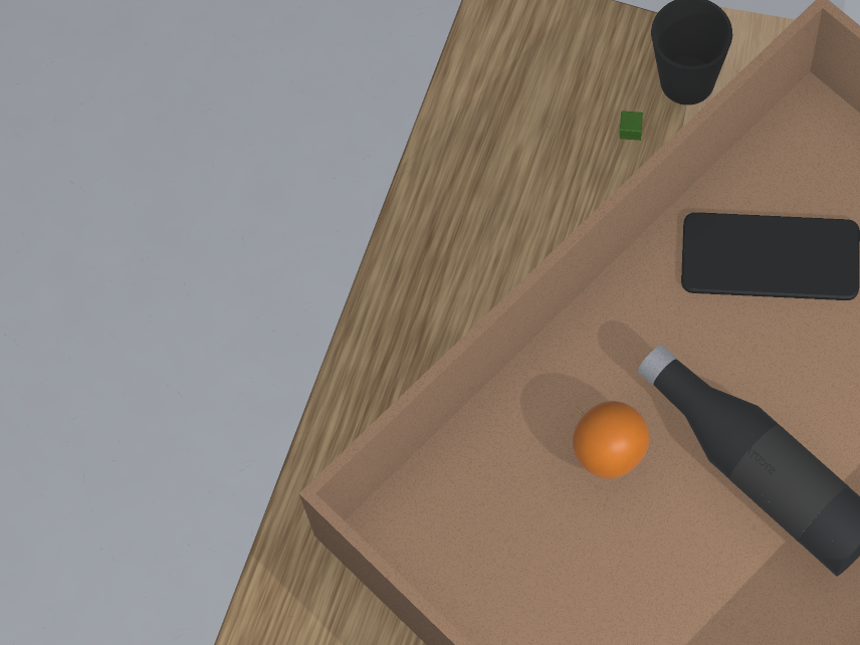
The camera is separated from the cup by 2.11 m.
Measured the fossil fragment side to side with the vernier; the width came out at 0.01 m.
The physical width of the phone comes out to 0.07 m.
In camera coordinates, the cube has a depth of 2.08 m.
